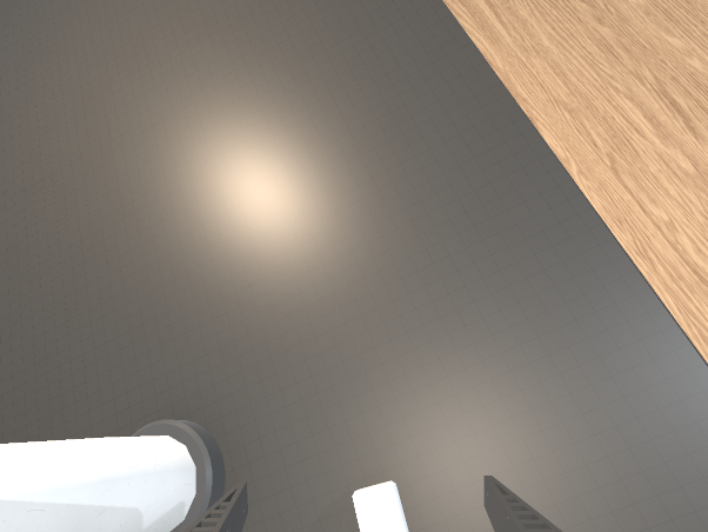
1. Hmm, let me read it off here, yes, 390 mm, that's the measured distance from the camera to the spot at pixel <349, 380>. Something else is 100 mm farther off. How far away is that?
490 mm
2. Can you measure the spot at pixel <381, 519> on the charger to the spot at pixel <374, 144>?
about 338 mm
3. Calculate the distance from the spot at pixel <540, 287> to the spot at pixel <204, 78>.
about 472 mm
